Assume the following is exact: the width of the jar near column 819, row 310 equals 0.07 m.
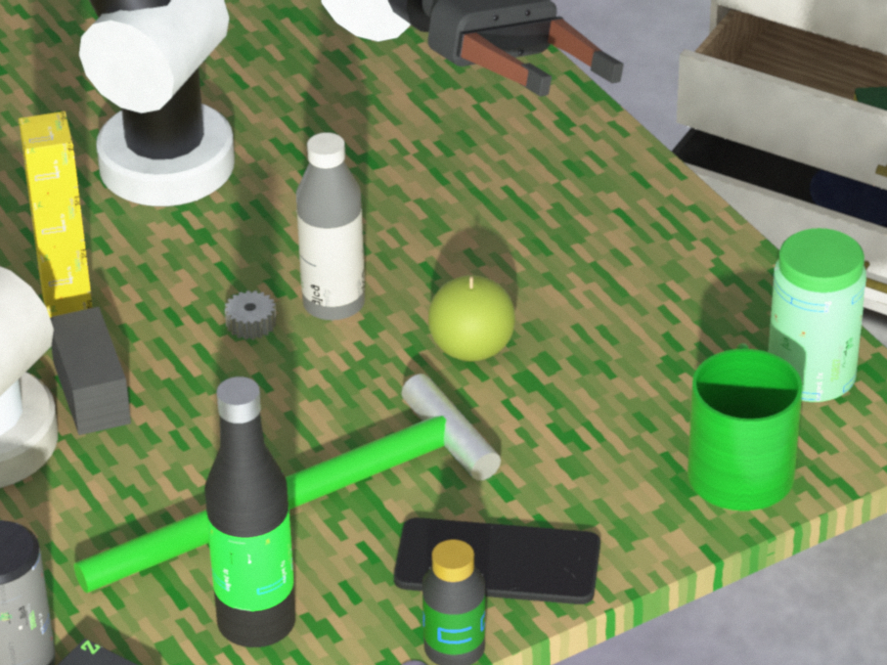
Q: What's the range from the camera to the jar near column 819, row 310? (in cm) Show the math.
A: Physical span ~ 7.0 cm (given)
Edges: (771, 310), (861, 319)
Span in the image = sqrt((861 - 771)**2 + (319 - 310)**2) = 90 px
Focal length ~ 3000 px
Distance = focal length * physical span / span in the image = 3000 * 7.0 / 90 = 233.3 cm
